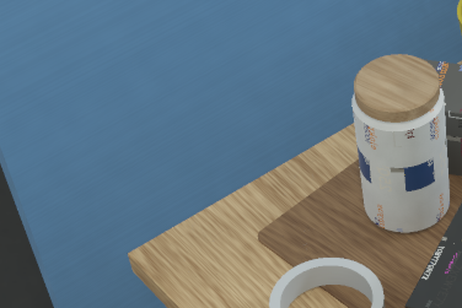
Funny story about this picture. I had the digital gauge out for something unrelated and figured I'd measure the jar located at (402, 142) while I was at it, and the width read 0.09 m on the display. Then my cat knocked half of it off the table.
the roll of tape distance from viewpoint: 1.64 m
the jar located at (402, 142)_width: 0.09 m
